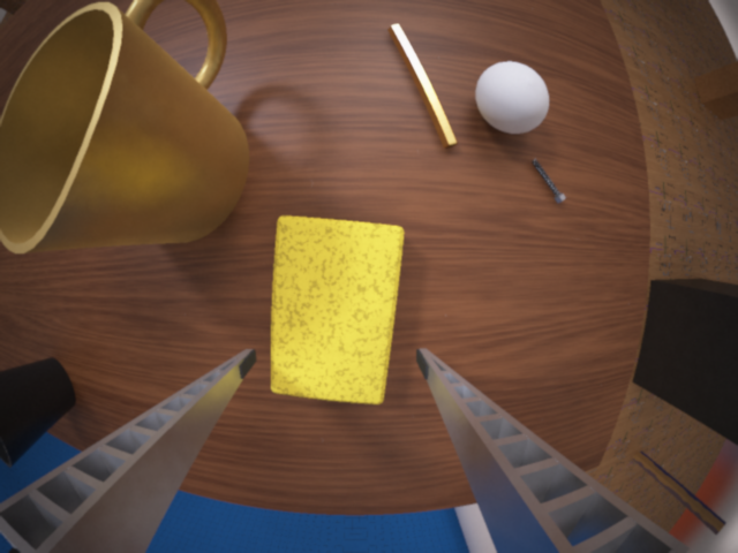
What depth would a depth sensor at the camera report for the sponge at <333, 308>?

13.1 centimetres.

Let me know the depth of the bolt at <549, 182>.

14.6 centimetres.

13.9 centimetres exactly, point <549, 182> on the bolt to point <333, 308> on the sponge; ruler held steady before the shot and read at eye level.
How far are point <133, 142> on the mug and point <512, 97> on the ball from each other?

14.8 centimetres.

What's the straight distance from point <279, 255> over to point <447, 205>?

8.8 centimetres.

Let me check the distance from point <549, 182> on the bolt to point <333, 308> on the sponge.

13.9 centimetres.

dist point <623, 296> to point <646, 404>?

178.7 centimetres.

